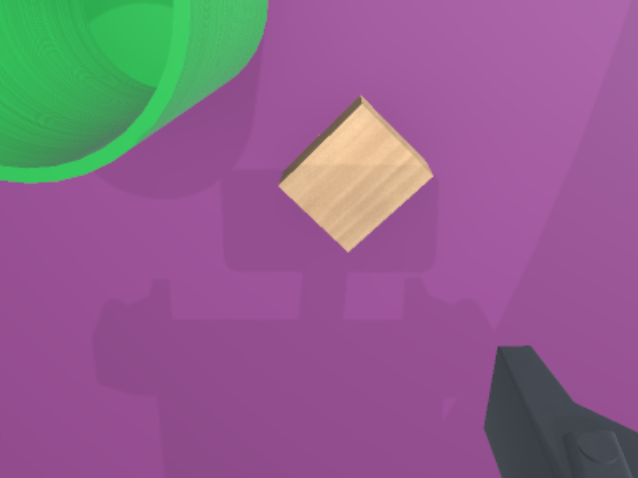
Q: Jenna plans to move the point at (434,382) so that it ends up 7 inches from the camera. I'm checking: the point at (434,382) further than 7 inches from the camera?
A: yes
